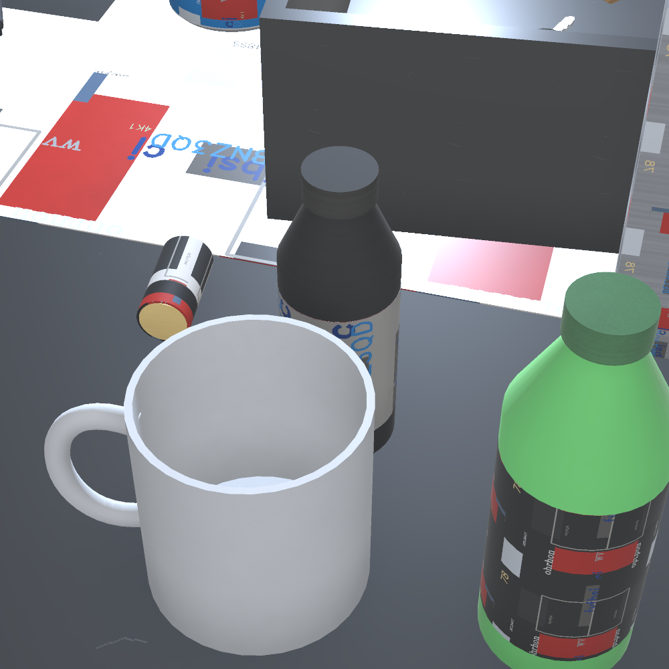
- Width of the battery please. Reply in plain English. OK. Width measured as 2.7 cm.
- Measured across, the battery comes to 2.7 cm.
